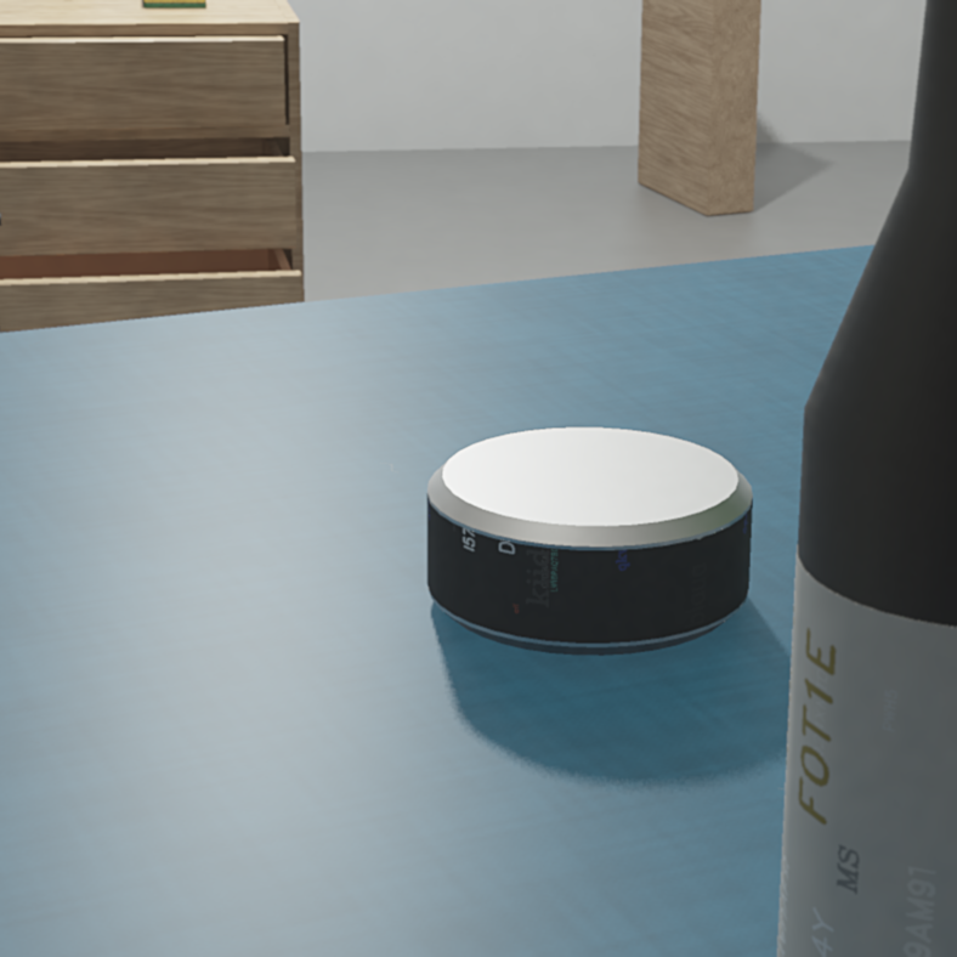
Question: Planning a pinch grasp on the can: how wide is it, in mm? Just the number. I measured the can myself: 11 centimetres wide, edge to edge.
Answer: 110

